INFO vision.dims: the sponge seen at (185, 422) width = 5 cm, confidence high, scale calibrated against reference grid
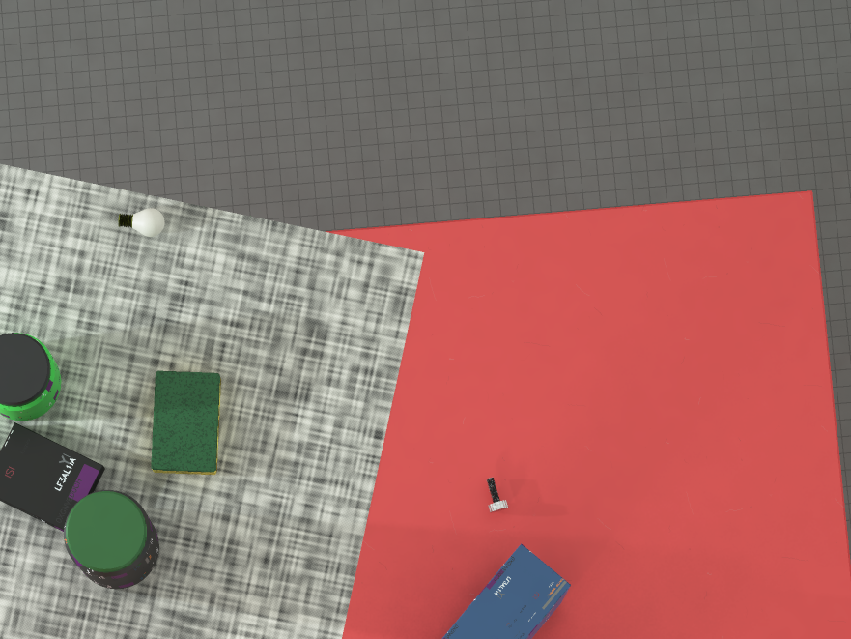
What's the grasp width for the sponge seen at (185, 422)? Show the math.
Actual span = 5.0 cm (as stated)
So the width is 5.0 cm.
